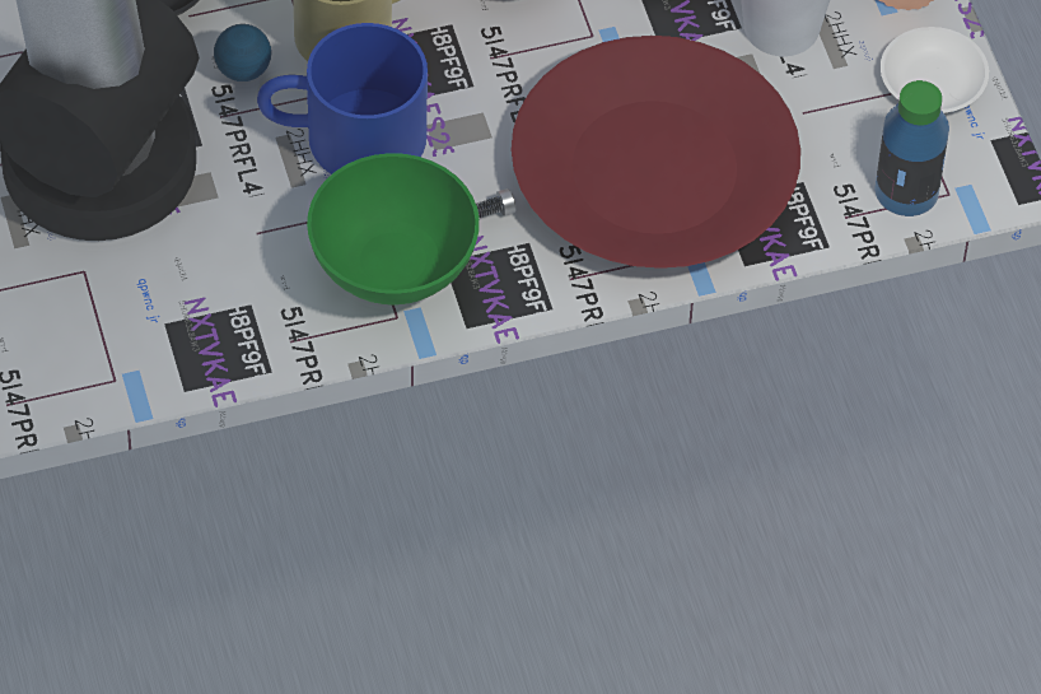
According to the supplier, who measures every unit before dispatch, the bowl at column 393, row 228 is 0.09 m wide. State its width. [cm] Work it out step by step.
Physical size ≈ 9.0 cm (as stated)
There's nothing to calculate: the width is 9.0 cm.
